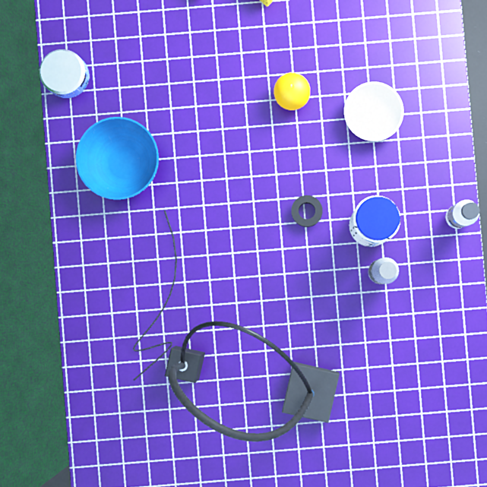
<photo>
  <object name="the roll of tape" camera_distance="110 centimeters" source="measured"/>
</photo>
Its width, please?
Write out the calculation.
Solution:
Depth = 110.0 cm (your figure)
Edges: (291, 211), (322, 211)
Size in the image = 322 − 291 = 31 px
Focal length ≈ 680 px
True size = depth × size in the image ÷ focal length = 110.0 × 31 ÷ 680 = 5.0 cm
